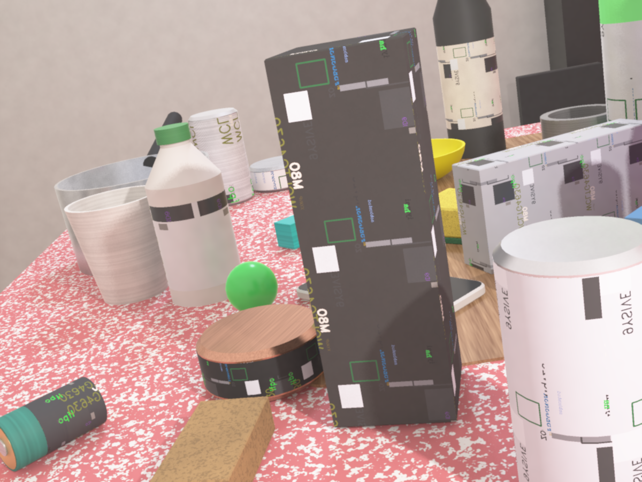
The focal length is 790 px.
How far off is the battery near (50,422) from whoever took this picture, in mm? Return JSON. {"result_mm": 472}
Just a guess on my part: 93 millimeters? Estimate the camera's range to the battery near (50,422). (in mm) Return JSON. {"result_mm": 472}
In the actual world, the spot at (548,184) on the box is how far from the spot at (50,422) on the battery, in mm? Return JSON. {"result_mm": 413}
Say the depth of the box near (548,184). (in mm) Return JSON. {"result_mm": 639}
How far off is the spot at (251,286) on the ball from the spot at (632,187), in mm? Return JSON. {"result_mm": 333}
